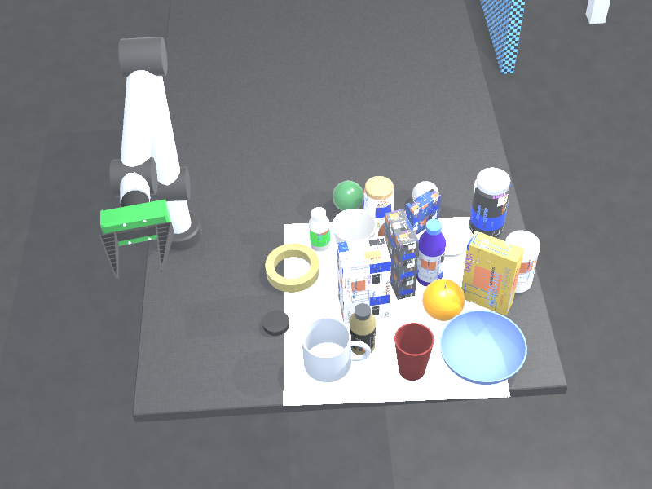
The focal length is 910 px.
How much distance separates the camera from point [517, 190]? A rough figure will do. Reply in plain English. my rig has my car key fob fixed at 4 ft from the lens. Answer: Point [517, 190] has a depth from the camera of 10 ft.
